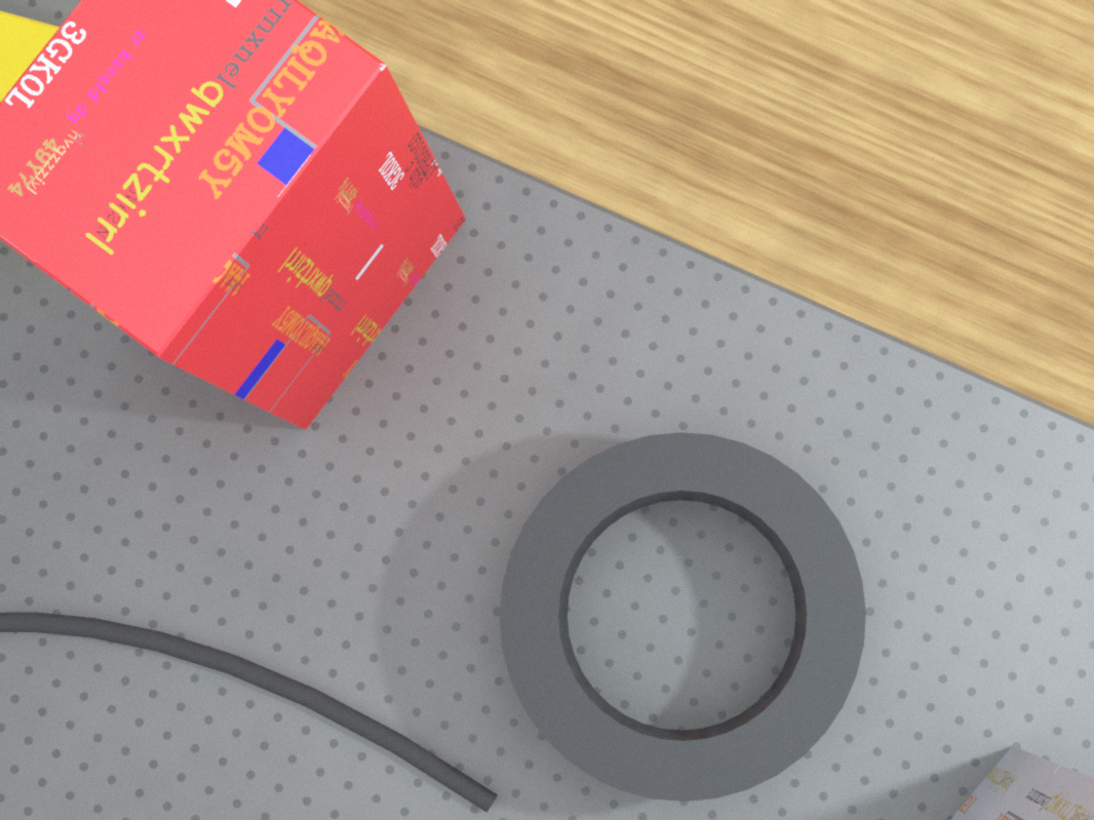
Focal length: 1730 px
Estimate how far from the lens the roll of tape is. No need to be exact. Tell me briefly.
The depth is 53 cm.
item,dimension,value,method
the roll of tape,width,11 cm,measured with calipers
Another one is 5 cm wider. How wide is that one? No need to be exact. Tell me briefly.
It works out to 16 cm.
